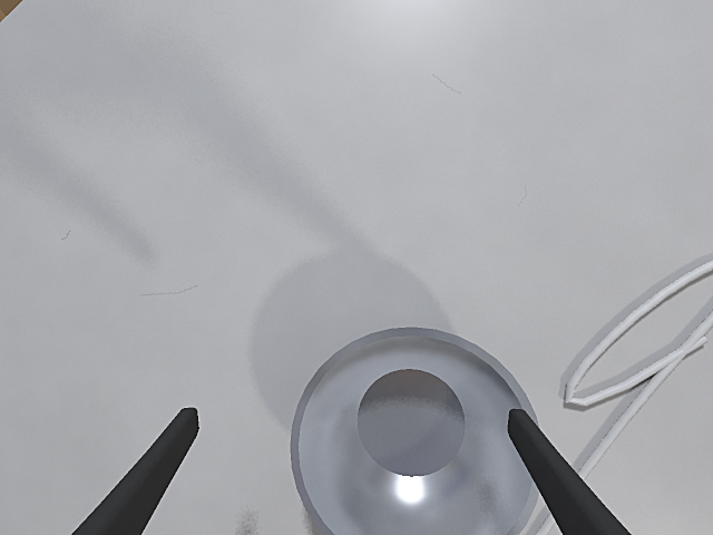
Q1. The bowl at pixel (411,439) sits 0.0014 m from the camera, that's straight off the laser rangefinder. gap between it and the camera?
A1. It looks closer to 0.16 m, so I'd double-check that 0.0014 m.

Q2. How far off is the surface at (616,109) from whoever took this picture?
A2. 0.158 m.

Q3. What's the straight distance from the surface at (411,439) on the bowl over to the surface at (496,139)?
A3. 0.127 m.

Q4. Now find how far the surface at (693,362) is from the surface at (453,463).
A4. 0.1 m.

